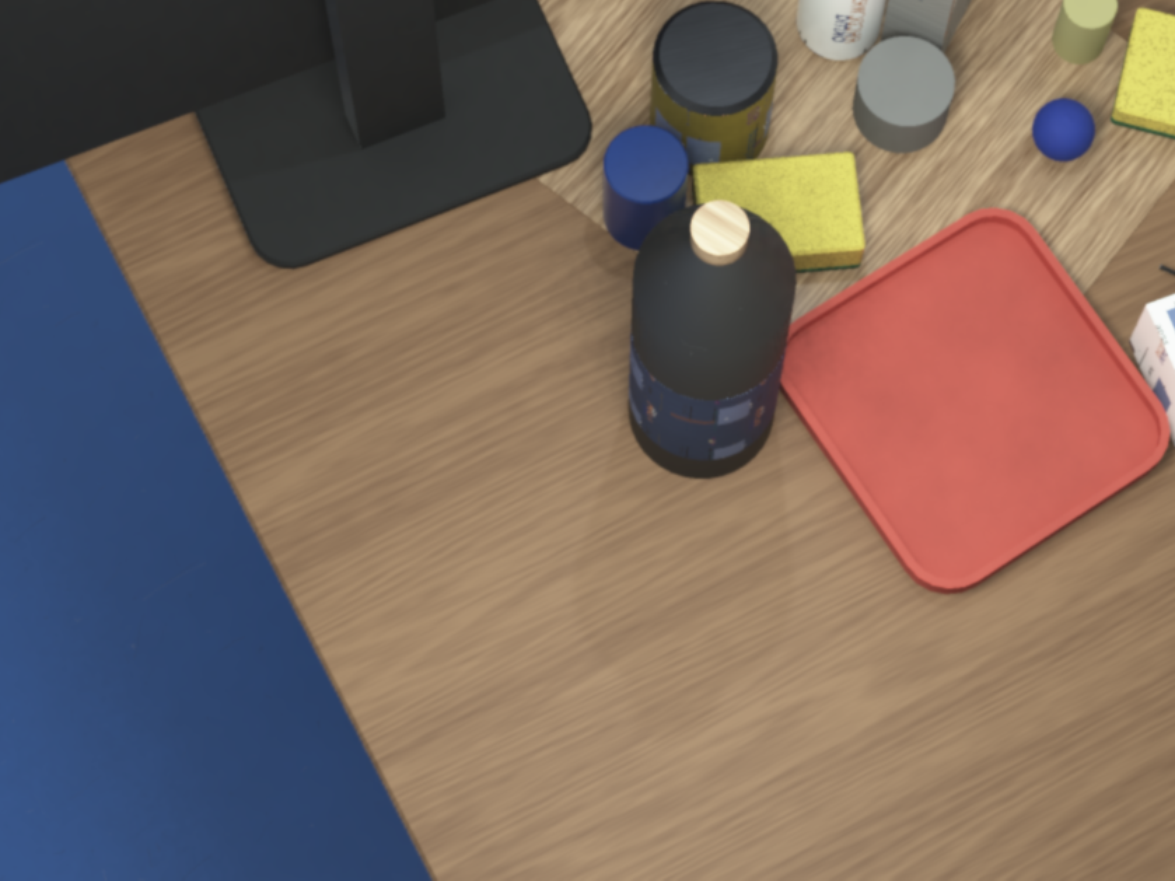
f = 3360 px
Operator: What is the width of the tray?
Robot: ~19 cm.
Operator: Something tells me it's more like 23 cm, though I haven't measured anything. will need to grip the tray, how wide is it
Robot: ~19 cm.
